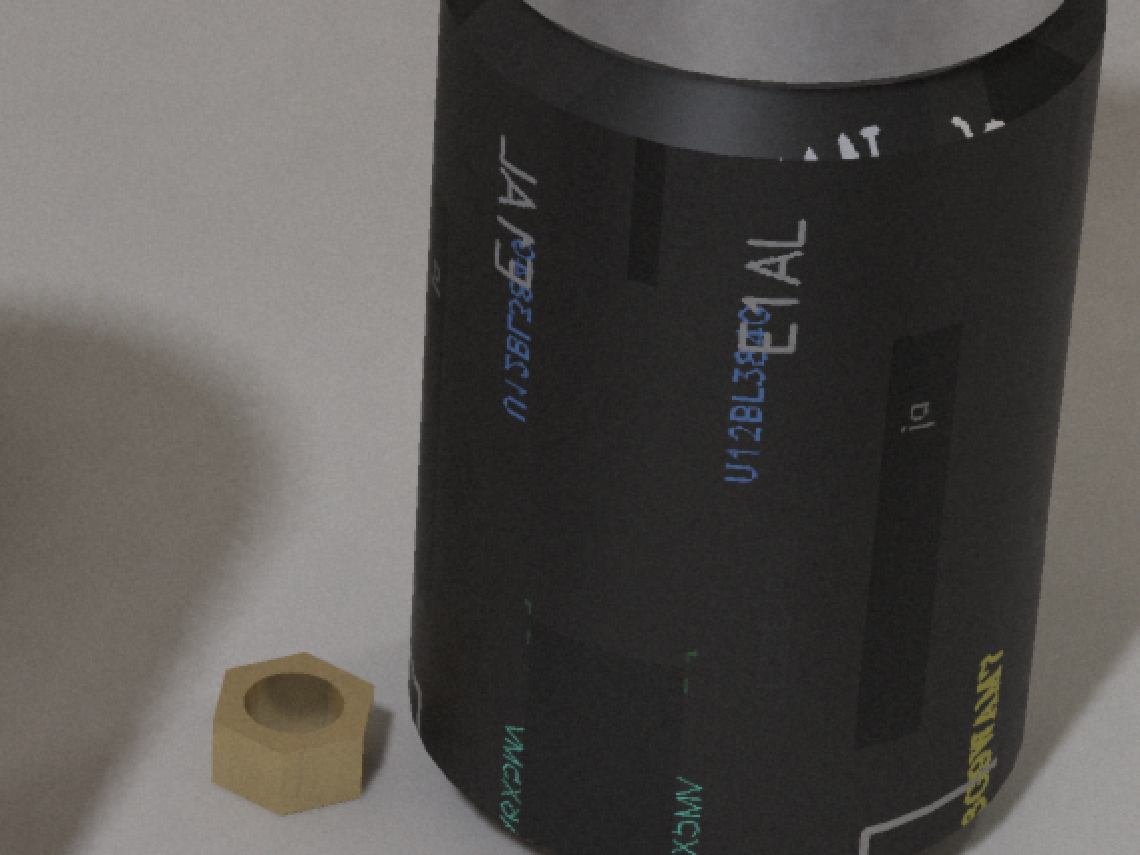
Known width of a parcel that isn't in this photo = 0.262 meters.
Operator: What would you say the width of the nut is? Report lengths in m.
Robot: Width-wise, the nut comes in at 0.017 m.
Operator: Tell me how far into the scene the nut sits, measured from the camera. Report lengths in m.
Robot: The nut has a depth from the camera of 0.681 m.
